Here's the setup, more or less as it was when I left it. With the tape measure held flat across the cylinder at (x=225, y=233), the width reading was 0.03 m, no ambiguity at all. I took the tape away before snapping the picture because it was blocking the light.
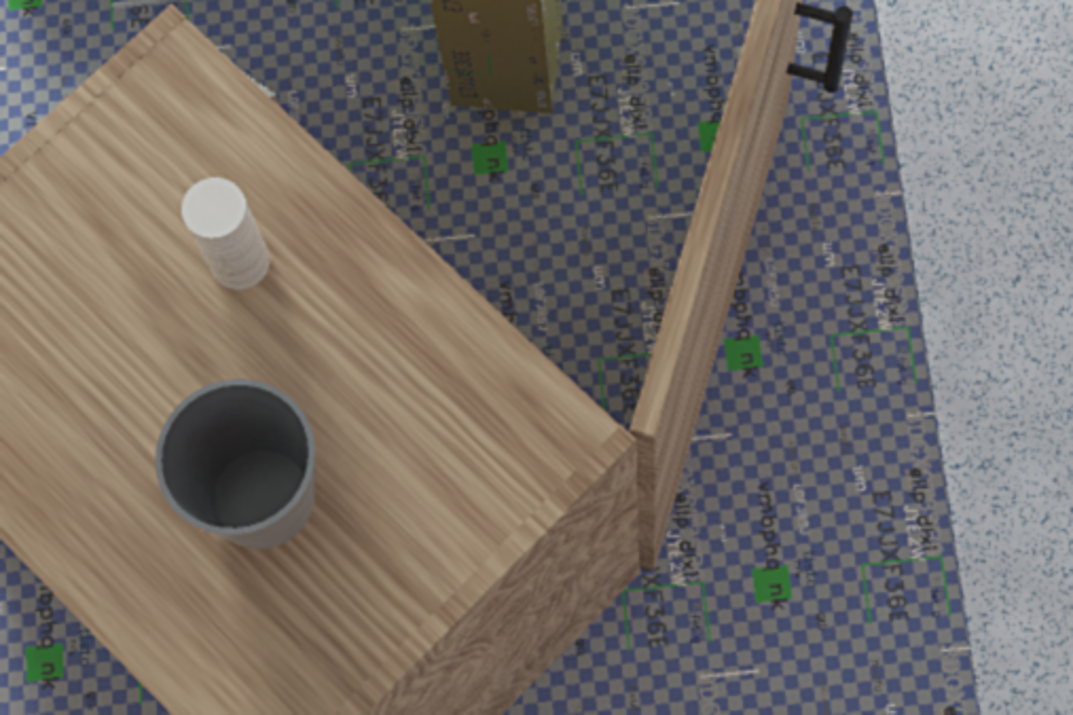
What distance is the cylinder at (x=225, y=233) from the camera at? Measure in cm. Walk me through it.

Real size = 3.0 cm (your figure)
Edges: (200, 246), (253, 220)
Size in the image = √((253 − 200)² + (246 − 220)²) = 59 px
Focal length ≈ 2560 px
Depth = focal length × real size ÷ size in the image = 2560 × 3.0 ÷ 59 = 130.2 cm
